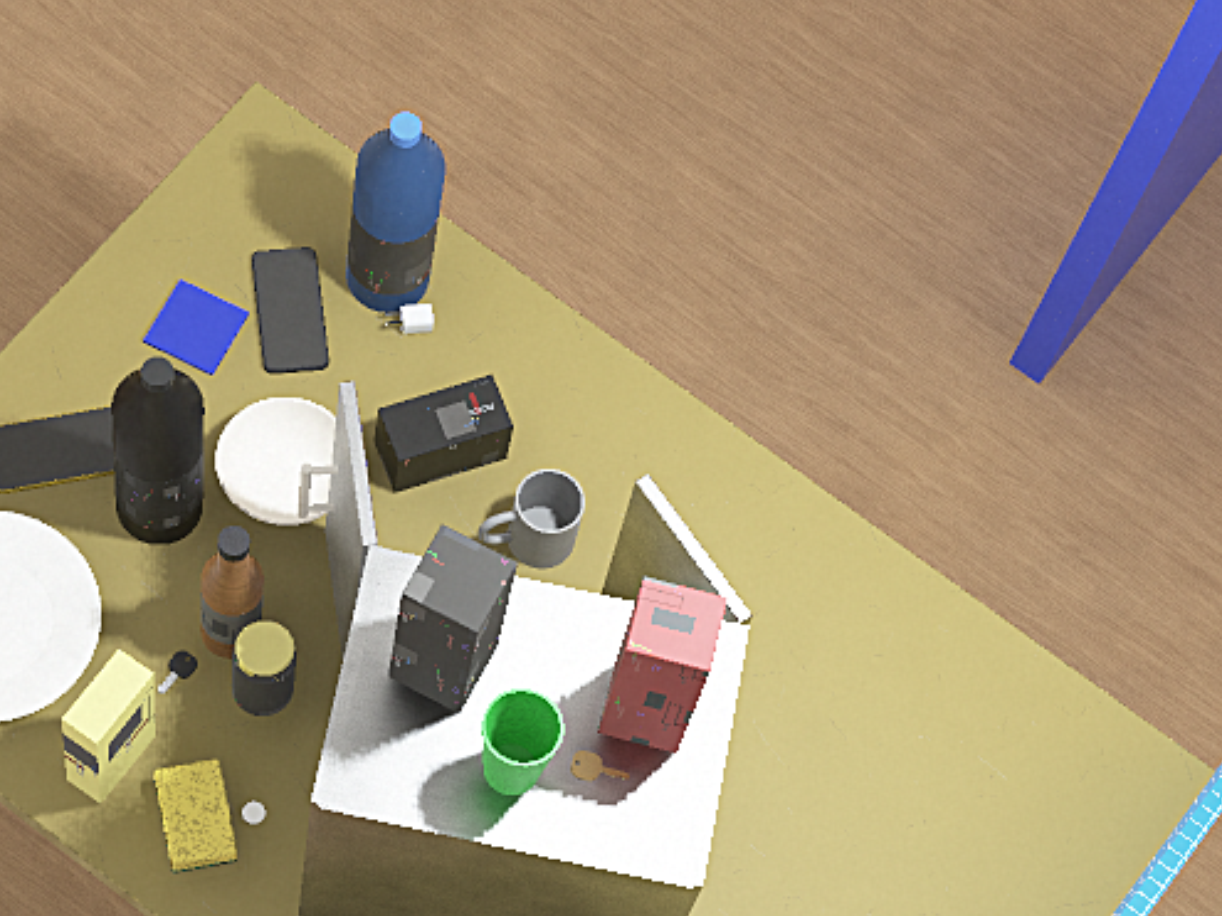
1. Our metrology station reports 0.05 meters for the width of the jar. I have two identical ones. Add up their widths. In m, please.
0.1 meters
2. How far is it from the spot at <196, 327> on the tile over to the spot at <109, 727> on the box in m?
0.45 meters
